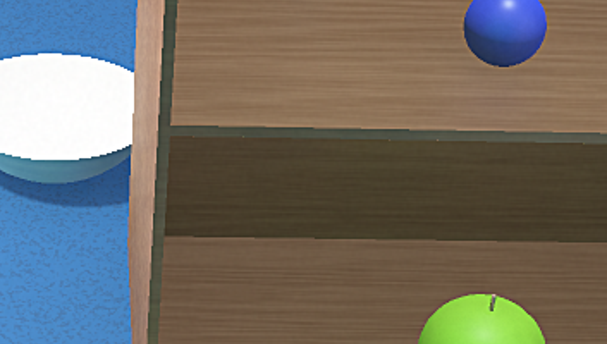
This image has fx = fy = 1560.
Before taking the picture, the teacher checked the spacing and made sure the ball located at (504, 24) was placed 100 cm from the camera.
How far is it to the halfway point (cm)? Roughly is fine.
50 cm
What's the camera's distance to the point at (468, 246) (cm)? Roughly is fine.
roughly 139 cm
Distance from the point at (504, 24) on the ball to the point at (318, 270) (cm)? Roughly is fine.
roughly 40 cm
